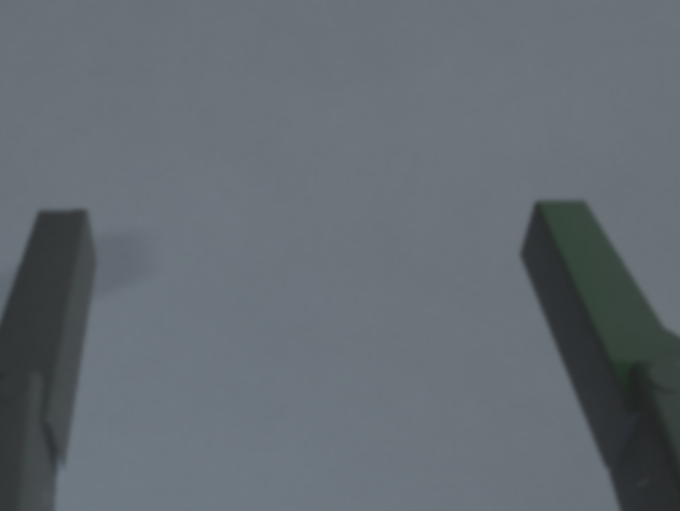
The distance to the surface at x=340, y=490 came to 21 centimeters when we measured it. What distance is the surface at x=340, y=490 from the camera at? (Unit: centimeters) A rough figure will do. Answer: 21 centimeters
